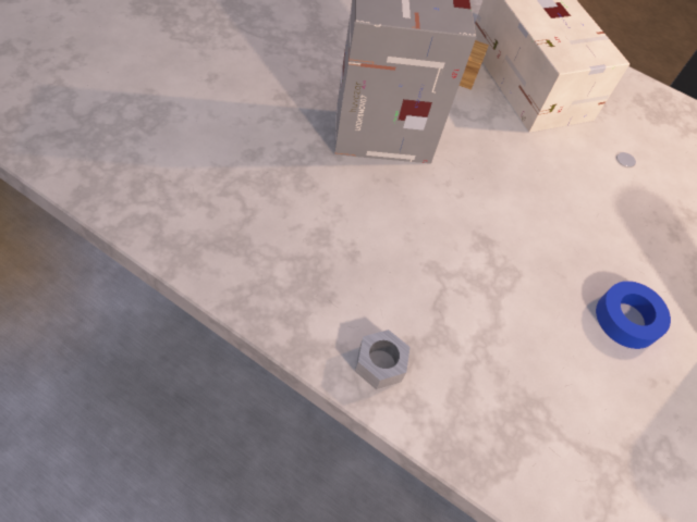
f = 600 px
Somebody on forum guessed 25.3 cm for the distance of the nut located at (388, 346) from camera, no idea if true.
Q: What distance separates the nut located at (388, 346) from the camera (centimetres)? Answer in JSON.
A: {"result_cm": 48.7}
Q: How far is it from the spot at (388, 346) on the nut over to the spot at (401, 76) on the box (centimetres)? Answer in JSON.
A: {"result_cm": 23.3}
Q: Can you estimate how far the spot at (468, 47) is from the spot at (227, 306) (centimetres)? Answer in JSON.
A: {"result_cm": 29.4}
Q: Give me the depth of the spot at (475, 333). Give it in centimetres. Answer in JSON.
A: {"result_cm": 51.6}
